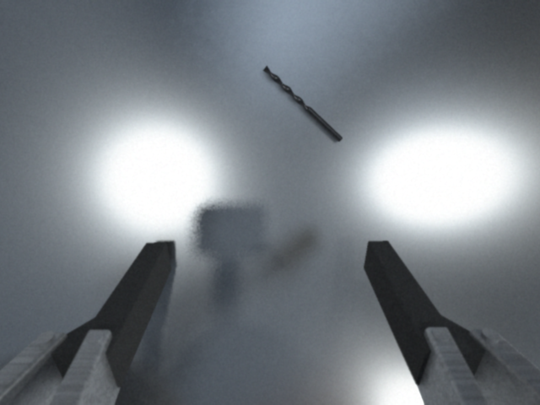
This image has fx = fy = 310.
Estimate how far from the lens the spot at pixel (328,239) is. Measured from the camera, the spot at pixel (328,239) is 18.5 centimeters away.
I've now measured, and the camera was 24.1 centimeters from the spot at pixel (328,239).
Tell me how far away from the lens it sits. The spot at pixel (328,239) sits 24.1 centimeters from the camera.
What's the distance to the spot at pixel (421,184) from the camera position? The spot at pixel (421,184) has a depth from the camera of 26.1 centimeters.
